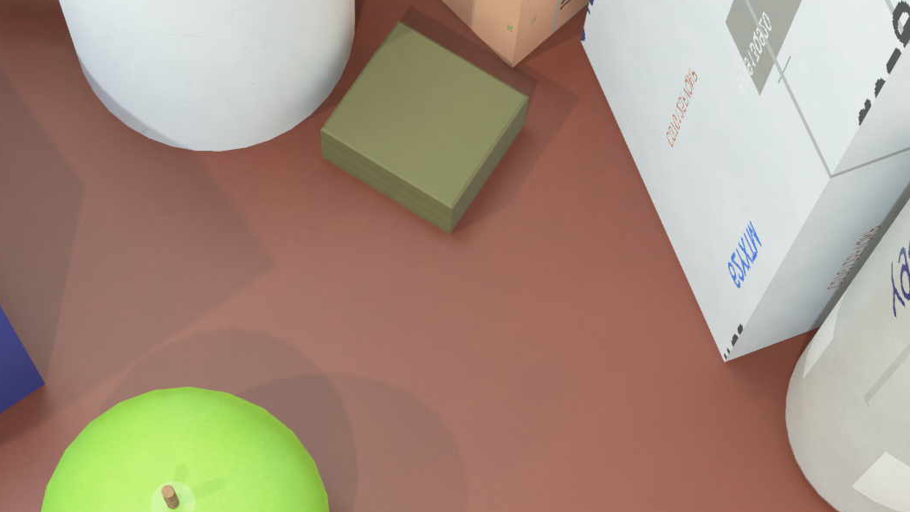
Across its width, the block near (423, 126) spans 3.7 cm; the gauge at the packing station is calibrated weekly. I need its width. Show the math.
Actual span ≈ 3.7 cm (from the question)
There's nothing to calculate: the width is 3.7 cm.
